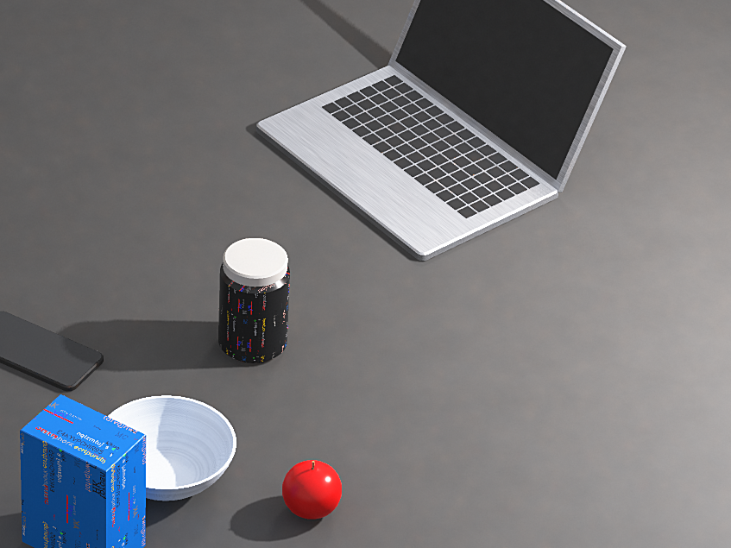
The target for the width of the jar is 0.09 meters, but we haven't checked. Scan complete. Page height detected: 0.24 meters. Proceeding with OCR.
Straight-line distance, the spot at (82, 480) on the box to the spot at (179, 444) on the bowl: 0.24 meters.
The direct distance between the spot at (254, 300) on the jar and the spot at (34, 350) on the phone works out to 0.25 meters.
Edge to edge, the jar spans 0.07 meters.
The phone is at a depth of 3.64 meters.
